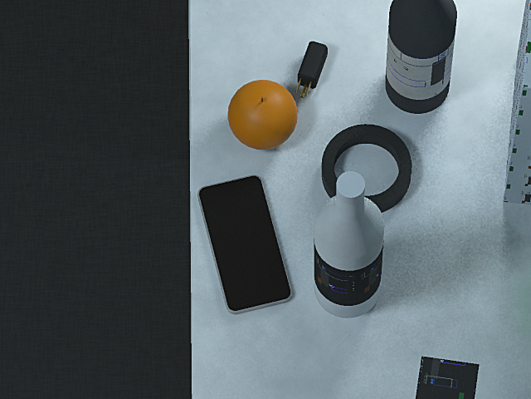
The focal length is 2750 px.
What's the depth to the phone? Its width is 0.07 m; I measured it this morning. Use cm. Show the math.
Real size ~ 7.0 cm (from the question)
Opposite edges: (211, 253), (277, 236)
Size in pixels = sqrt((277 - 211)**2 + (253 - 236)**2) = 68 px
Distance = focal length * real size / size in pixels = 2750 * 7.0 / 68 = 283.1 cm
